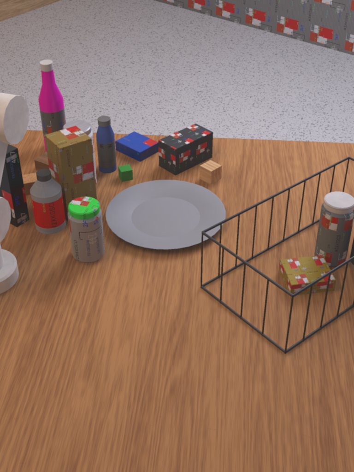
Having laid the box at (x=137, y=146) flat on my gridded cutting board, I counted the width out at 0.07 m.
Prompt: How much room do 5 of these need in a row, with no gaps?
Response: 0.35 m

